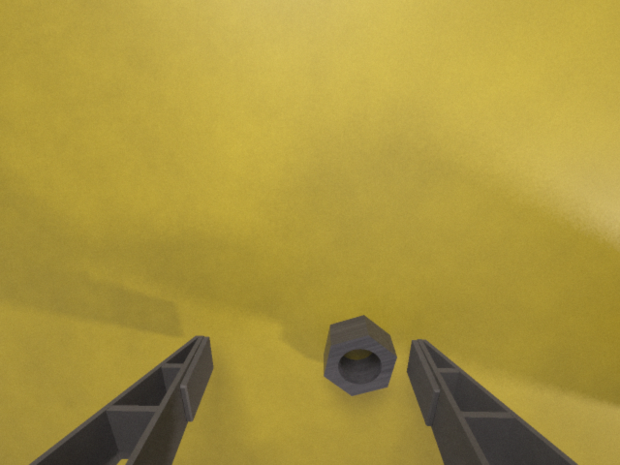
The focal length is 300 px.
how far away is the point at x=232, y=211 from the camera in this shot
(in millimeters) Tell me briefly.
115 mm or so.
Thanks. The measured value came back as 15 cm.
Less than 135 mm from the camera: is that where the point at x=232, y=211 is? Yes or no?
No
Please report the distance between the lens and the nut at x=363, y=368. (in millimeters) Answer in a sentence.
The camera is 167 mm from the nut at x=363, y=368.
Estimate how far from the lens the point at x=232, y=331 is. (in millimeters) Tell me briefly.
172 mm.
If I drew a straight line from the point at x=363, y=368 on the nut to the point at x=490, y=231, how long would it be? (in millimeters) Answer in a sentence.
It comes to 97 mm.
